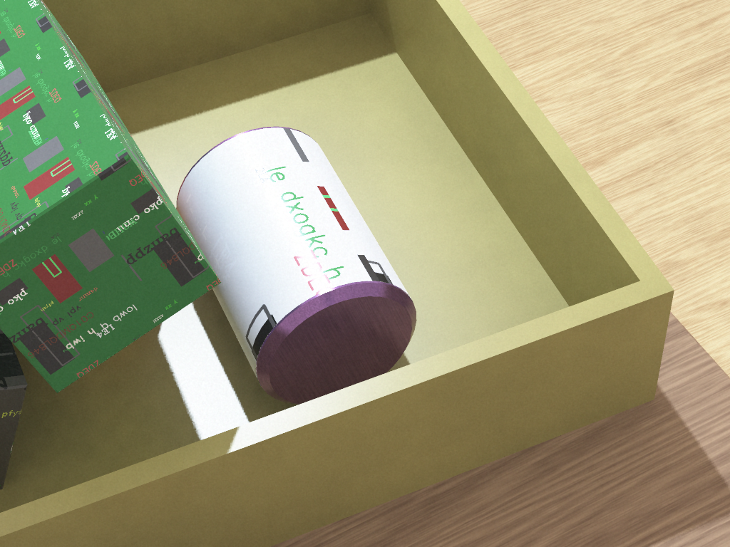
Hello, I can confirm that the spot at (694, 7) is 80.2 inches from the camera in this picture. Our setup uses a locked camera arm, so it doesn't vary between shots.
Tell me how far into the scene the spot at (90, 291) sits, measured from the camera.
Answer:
24.1 inches
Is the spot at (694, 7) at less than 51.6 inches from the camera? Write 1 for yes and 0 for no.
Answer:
0
